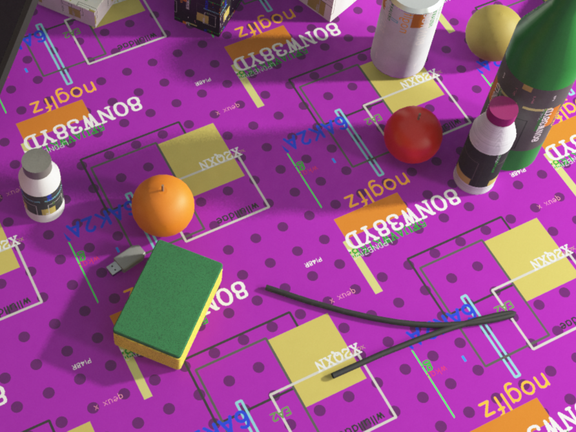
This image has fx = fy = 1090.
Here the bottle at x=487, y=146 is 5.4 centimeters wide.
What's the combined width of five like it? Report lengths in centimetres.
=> 27 centimeters
